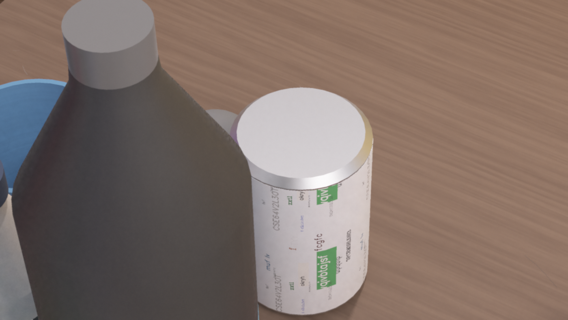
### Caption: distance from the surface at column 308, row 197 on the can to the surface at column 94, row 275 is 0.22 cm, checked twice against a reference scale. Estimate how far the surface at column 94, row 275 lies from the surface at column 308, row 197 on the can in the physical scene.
That 0.22 cm doesn't fit this picture. I'd estimate 0.22 m.

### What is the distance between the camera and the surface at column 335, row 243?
~0.691 m

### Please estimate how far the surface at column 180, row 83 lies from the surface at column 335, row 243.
~0.221 m

